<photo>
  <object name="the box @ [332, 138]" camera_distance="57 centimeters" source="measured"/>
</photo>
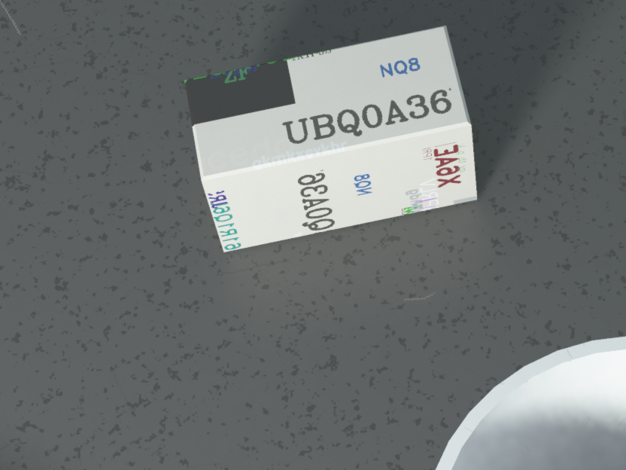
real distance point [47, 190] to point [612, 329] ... 18.3 centimeters
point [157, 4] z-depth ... 65.6 centimeters
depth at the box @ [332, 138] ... 57 centimeters
